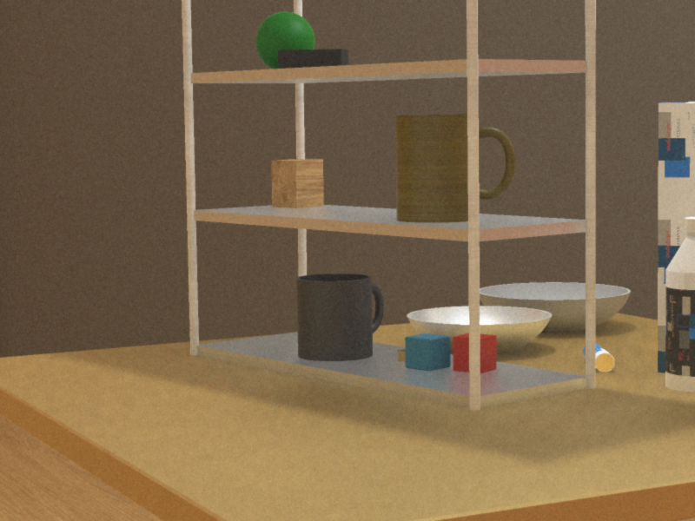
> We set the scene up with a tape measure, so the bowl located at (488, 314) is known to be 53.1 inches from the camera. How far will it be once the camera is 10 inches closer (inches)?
43.1 inches
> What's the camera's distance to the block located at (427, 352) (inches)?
45.2 inches
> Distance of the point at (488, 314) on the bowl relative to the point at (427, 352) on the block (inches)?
8.3 inches
